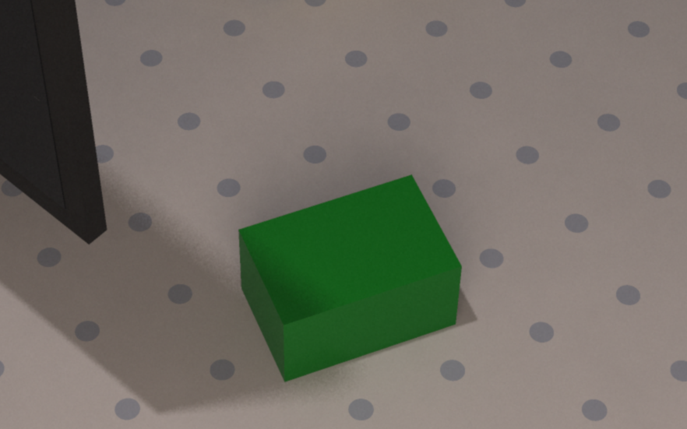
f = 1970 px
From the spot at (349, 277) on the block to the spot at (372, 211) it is 3.1 centimeters.
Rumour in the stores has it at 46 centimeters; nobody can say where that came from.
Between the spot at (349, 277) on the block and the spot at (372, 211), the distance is 3.1 centimeters.
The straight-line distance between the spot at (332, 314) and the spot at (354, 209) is 4.5 centimeters.
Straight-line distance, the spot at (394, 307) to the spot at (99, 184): 14.6 centimeters.
